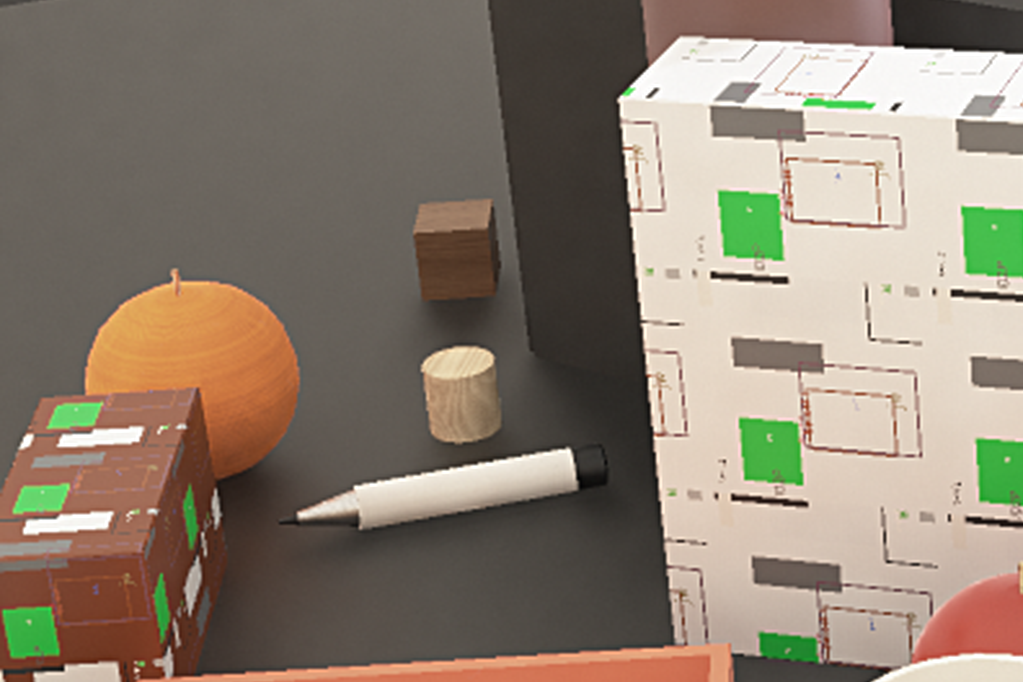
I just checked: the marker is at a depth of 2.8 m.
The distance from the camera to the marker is 2.8 m.
